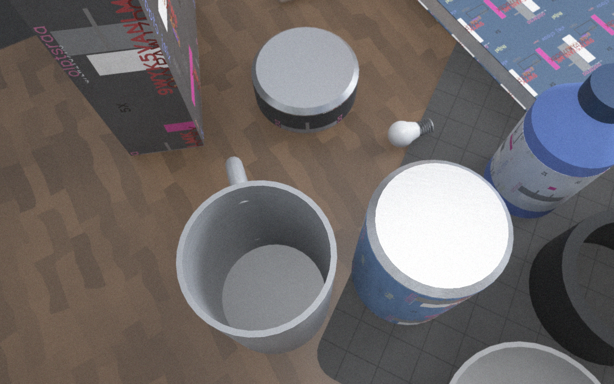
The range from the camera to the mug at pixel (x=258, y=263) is 0.336 meters.
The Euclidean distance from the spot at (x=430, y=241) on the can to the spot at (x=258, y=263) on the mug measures 0.145 meters.
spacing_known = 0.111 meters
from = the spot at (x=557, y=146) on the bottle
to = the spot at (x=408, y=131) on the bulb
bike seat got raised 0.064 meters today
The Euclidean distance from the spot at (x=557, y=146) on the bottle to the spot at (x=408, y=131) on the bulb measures 0.111 meters.
